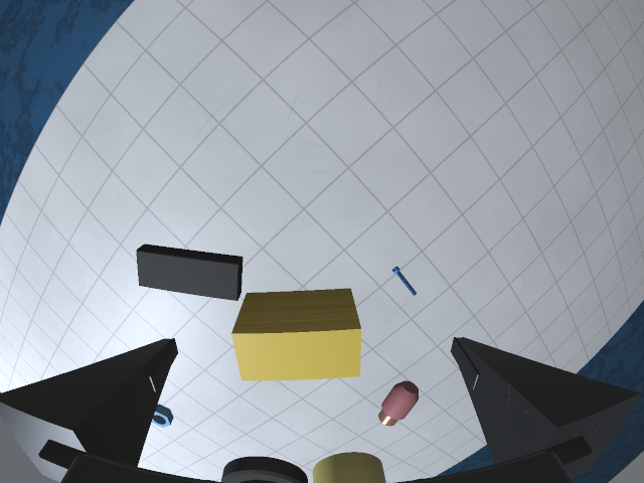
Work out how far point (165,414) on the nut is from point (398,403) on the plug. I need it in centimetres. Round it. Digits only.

20

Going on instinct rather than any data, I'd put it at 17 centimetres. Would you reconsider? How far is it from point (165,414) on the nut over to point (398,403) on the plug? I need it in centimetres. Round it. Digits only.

20

